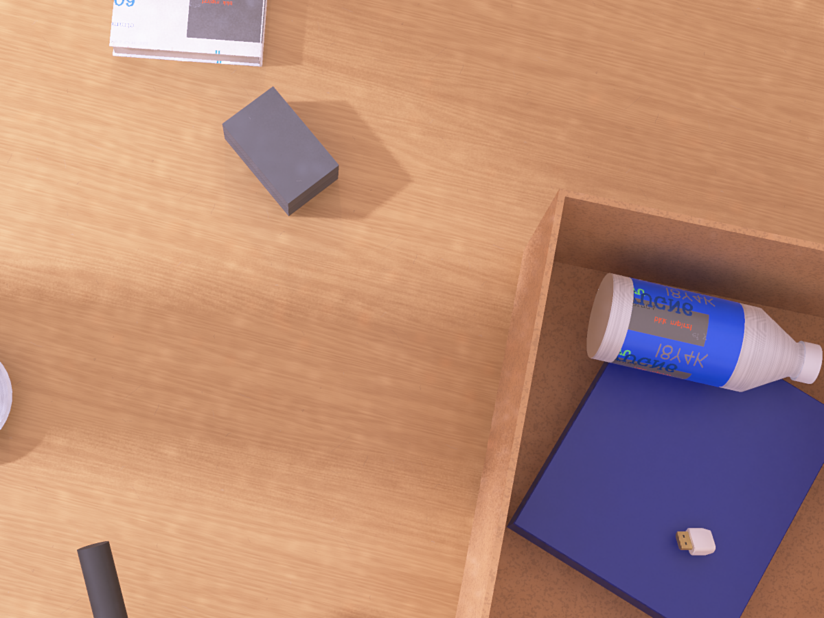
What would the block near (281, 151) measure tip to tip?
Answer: approx. 87 millimeters
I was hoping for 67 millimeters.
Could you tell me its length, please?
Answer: approx. 87 millimeters
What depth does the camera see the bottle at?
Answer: approx. 1048 millimeters
